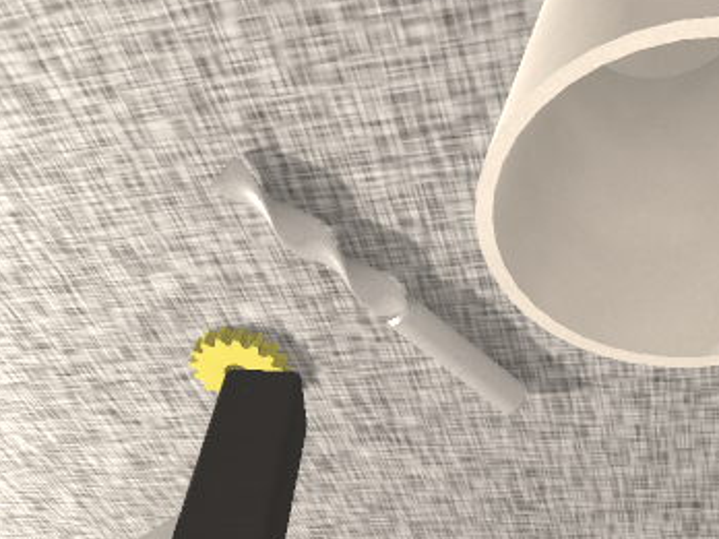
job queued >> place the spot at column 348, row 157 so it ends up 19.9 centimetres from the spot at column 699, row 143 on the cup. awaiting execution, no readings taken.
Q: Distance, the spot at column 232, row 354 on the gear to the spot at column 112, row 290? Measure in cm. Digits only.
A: 5
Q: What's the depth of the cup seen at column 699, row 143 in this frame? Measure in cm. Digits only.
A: 19.5
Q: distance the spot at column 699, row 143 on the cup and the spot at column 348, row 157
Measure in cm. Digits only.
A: 10.4
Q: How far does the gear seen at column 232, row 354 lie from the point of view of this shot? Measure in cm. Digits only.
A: 32
